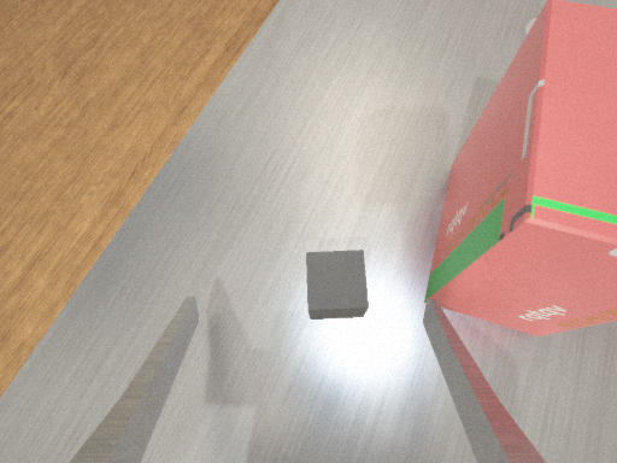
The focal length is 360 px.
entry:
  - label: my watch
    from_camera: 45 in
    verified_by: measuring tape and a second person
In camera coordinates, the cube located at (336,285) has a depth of 5 in.
